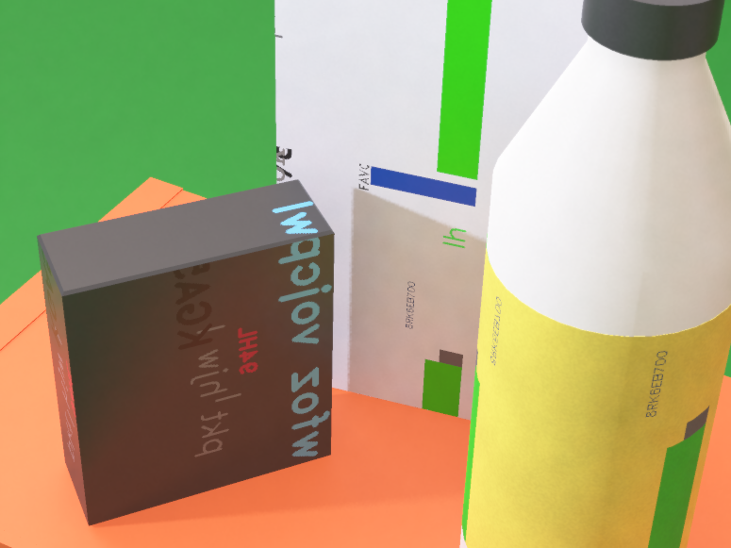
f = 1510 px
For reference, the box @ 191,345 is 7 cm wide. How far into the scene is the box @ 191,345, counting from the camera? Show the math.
True span ≈ 7.0 cm, as given
Edge pixels: (54, 382), (332, 322)
Apparent span = √((332 − 54)² + (382 − 322)²) = 284 px
Distance from the camera = focal length × true span / apparent span = 1510 × 7.0 / 284 = 37.2 cm
